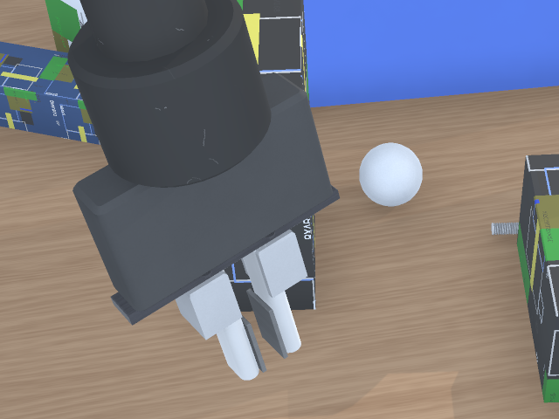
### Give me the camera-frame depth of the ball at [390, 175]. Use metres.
0.803 meters

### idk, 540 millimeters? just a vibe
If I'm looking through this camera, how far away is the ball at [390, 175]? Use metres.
0.803 meters

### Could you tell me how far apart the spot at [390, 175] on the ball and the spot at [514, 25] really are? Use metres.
0.145 meters

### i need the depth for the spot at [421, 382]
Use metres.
0.735 meters

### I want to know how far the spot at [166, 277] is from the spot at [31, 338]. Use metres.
0.241 meters

